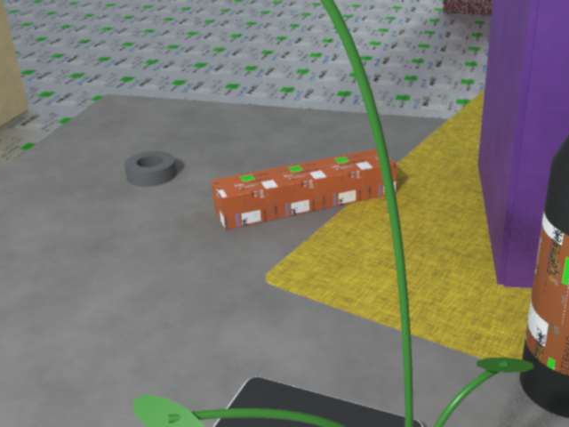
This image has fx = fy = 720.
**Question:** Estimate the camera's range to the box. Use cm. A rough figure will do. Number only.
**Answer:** 78

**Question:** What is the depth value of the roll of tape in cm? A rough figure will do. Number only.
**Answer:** 86

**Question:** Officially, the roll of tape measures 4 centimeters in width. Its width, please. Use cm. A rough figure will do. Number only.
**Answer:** 4

